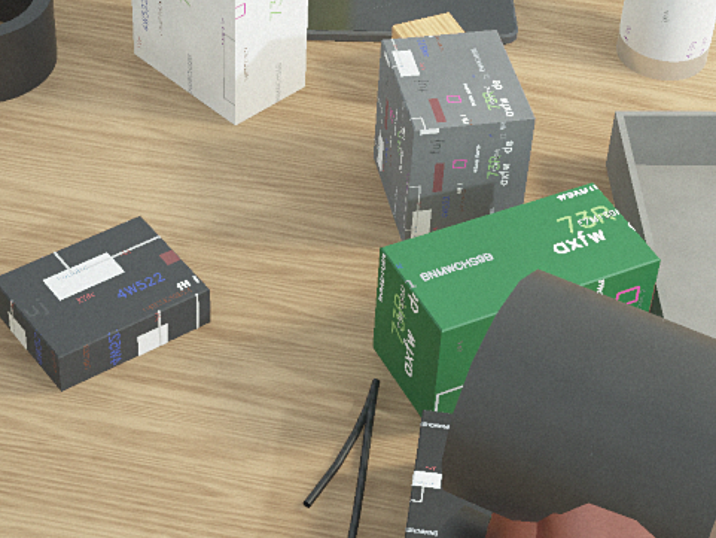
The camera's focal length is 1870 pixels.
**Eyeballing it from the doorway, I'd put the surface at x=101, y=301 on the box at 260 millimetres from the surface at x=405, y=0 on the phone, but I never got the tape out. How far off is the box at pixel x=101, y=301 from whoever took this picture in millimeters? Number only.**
968

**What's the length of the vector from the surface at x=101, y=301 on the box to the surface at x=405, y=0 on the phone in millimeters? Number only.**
344

